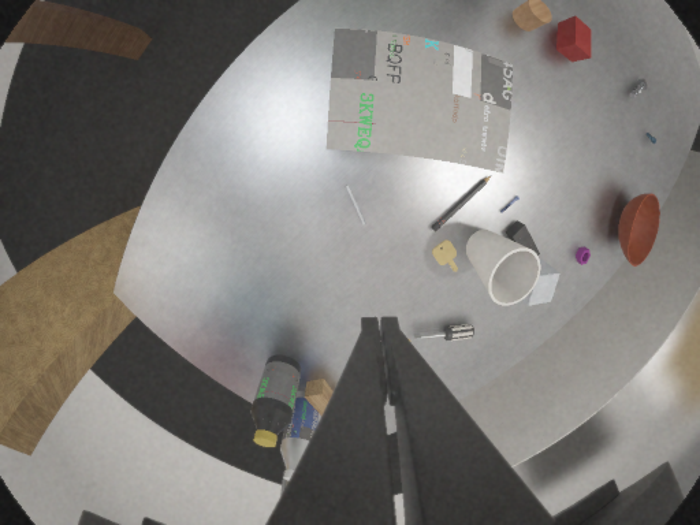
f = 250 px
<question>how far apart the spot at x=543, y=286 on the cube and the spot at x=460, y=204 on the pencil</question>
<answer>6.5in</answer>
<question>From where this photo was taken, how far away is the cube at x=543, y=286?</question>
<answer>10.7in</answer>
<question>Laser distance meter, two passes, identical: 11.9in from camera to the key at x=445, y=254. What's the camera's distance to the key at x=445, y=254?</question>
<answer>11.9in</answer>
